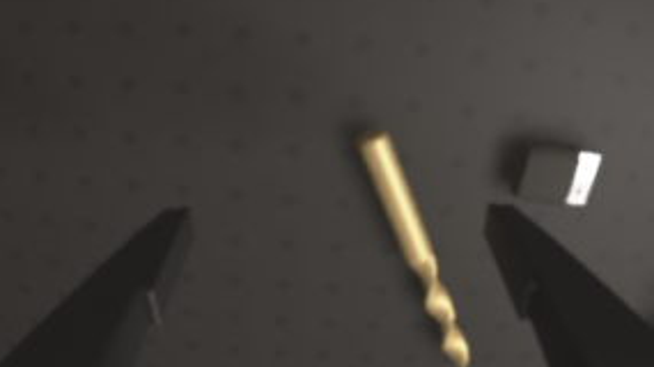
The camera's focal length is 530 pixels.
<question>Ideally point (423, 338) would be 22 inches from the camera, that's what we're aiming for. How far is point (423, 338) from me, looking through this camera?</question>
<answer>8.5 inches.</answer>
